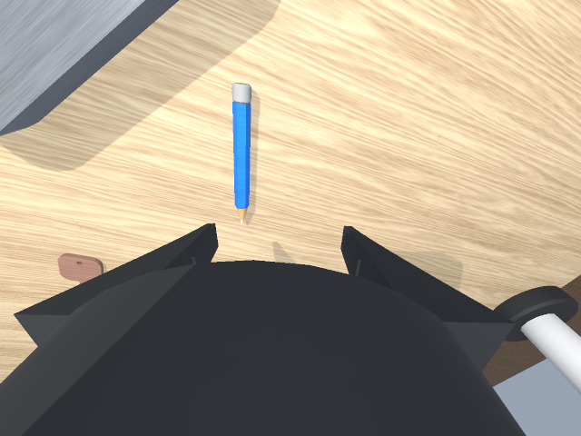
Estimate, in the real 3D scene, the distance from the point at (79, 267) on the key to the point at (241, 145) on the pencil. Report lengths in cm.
16 centimetres.
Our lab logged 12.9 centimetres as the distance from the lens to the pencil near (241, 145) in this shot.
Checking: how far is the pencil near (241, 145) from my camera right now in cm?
12.9 centimetres.
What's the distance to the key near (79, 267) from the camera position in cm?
17.4 centimetres.
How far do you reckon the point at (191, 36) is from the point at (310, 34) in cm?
5.6 centimetres.
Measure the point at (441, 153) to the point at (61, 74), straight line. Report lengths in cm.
20.3 centimetres.
